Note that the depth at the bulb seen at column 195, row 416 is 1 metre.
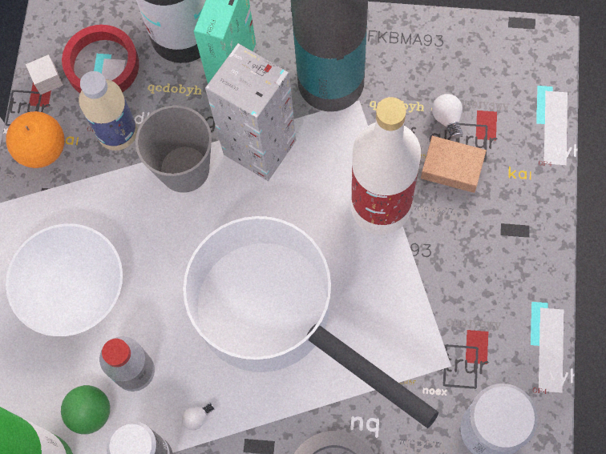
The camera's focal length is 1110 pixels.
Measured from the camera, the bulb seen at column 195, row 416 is 1 metre away.
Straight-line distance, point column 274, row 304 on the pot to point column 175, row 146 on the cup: 0.2 metres.
